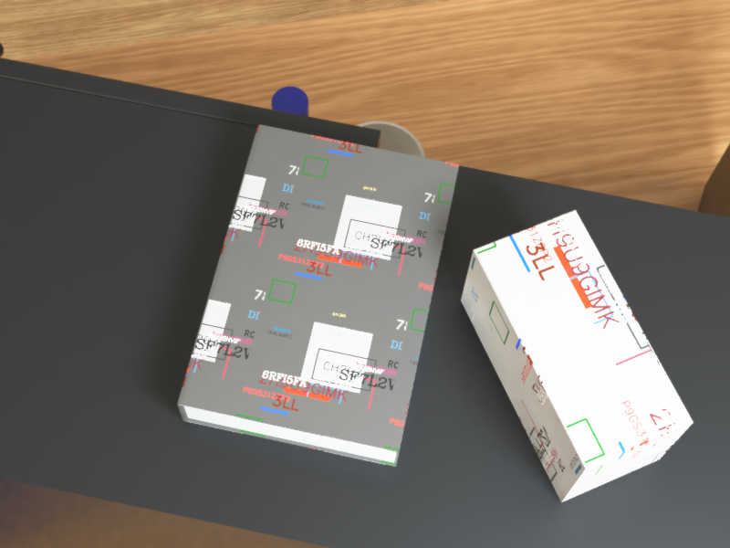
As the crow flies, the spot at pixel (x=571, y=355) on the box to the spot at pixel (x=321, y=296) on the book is 14.8cm.
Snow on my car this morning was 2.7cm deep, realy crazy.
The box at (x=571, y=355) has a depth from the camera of 65.7cm.
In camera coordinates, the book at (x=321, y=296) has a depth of 71.3cm.
